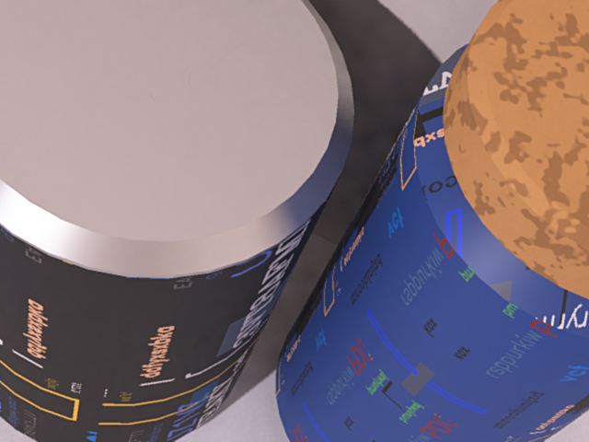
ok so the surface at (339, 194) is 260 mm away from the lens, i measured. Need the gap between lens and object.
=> 260 mm
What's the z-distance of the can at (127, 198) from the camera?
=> around 157 mm
